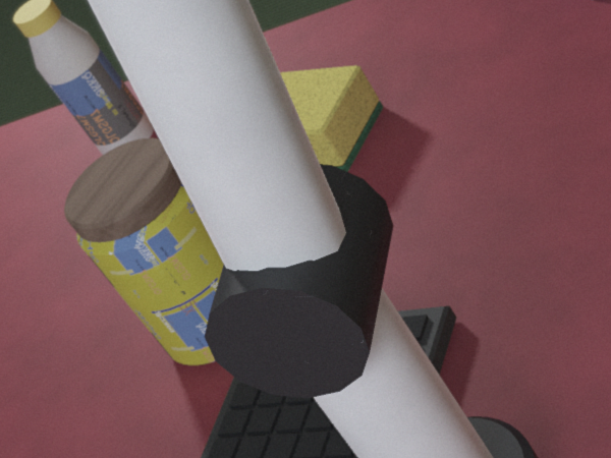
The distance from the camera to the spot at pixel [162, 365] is 949 millimeters.
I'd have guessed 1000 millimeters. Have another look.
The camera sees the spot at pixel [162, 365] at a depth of 949 millimeters.
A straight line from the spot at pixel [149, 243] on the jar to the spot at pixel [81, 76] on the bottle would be 278 millimeters long.
